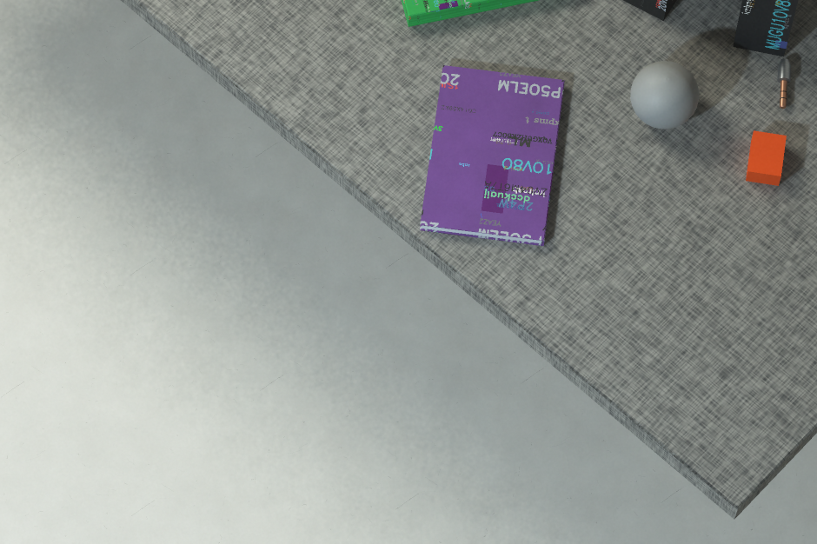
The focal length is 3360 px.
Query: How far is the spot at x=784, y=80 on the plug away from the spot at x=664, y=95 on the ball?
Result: around 0.14 m
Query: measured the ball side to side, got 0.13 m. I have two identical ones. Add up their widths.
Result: 0.26 m
